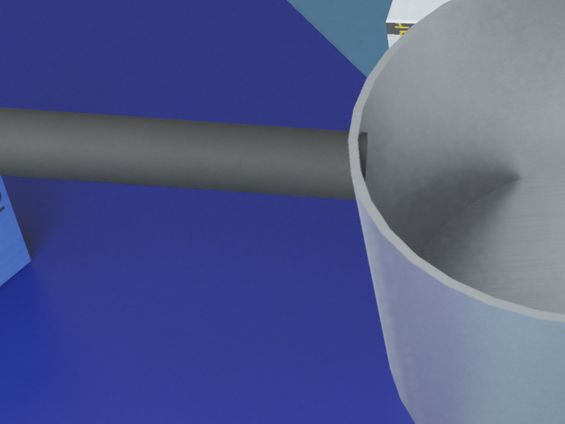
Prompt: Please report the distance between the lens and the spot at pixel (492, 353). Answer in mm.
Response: 522

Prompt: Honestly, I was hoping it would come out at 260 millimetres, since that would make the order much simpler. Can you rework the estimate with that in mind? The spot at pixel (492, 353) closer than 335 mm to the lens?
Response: no

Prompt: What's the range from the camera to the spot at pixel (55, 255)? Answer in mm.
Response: 684

